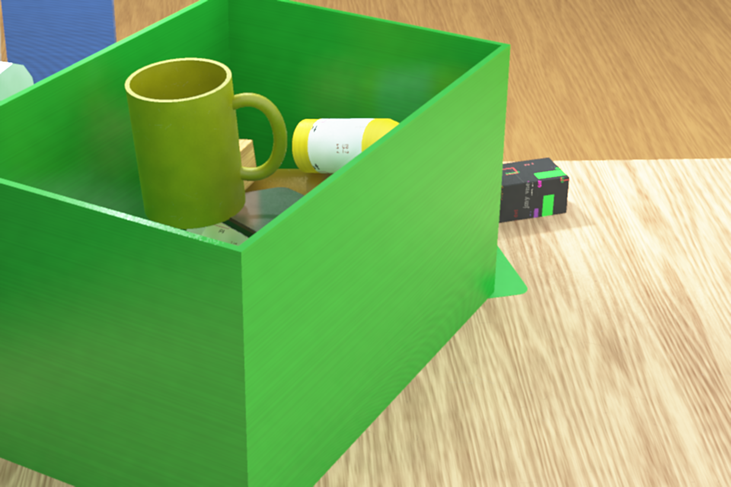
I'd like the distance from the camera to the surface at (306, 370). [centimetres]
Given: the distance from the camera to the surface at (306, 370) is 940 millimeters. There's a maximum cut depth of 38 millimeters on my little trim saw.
94

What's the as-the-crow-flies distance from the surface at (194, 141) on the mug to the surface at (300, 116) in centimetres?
20.8

